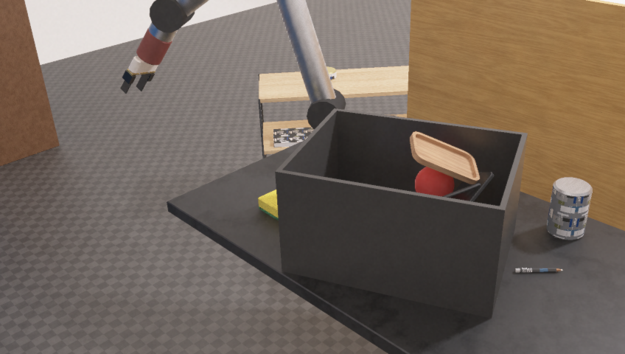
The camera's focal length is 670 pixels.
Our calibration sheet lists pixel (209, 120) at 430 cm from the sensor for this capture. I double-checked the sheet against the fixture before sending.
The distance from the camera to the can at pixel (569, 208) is 132.5 cm.
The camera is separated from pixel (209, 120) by 430 cm.
